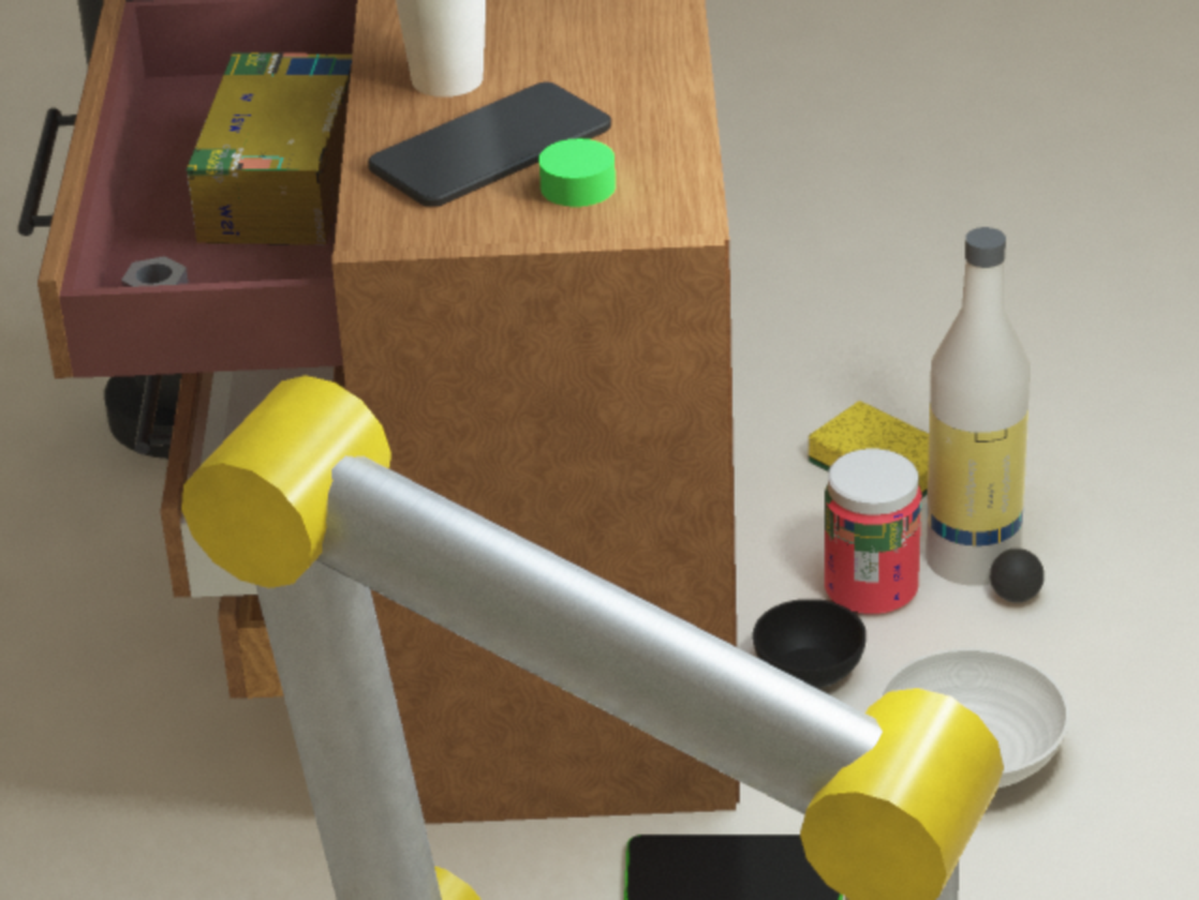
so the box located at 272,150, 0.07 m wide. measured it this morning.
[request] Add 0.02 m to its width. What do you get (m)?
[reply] 0.09
